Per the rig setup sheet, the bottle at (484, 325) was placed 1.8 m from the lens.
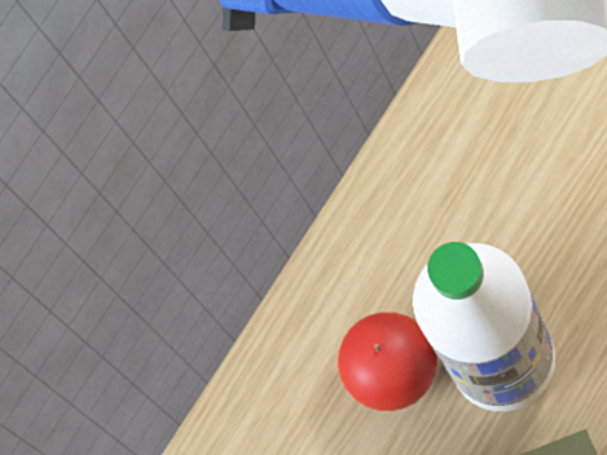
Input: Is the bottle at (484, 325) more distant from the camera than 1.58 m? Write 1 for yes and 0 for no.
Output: 1
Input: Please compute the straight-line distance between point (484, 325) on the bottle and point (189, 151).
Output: I get 1.09 m.
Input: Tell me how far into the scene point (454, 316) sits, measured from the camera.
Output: That's 1.79 m.
